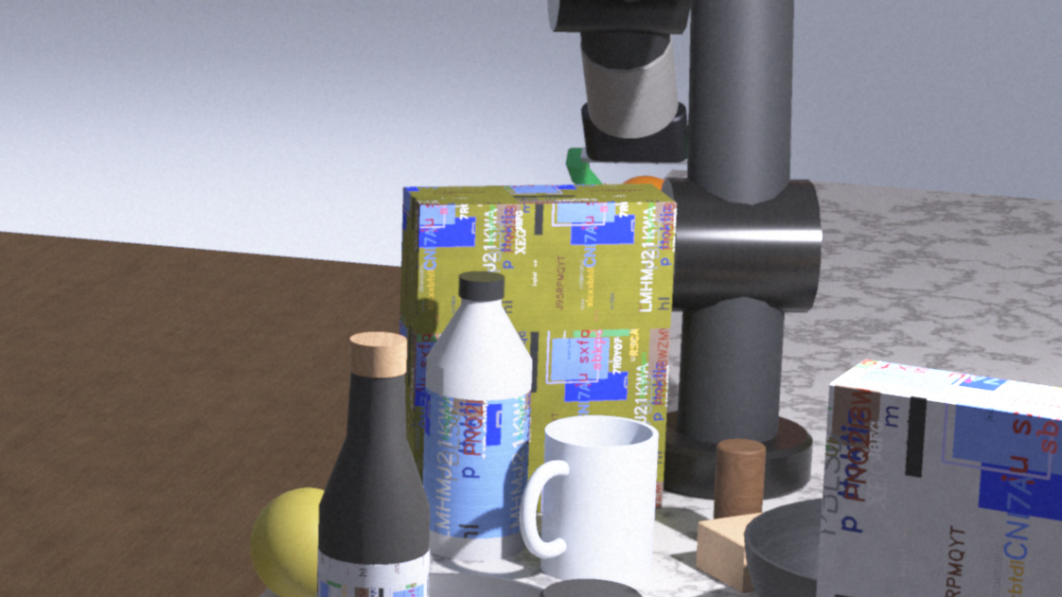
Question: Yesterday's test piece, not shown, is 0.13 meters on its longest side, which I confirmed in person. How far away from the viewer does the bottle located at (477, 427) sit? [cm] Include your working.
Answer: Actual size ~ 18.9 cm
Edge pixels: (472, 560), (481, 271)
Size in pixels = sqrt((481 - 472)**2 + (560 - 271)**2) = 289 px
Focal length ~ 3070 px
Depth = focal length * actual size / size in pixels = 3070 * 18.9 / 289 = 200.8 cm
